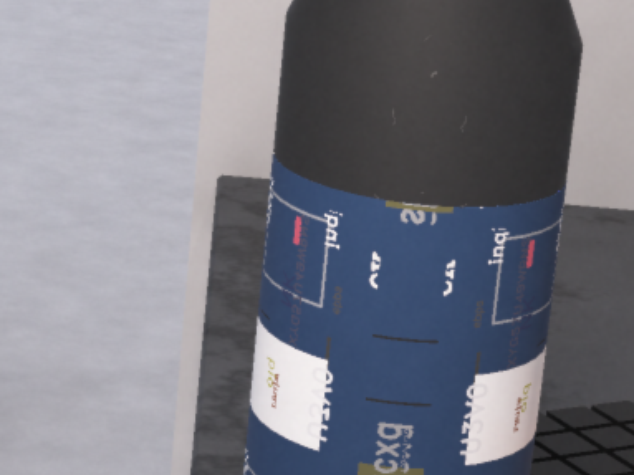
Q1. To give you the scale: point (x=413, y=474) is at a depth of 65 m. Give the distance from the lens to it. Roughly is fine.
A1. 65 m can't be right. It looks like about 65 centimetres.

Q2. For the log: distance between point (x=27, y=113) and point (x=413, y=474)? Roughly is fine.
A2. 312 centimetres.

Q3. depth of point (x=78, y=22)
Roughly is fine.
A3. 431 centimetres.

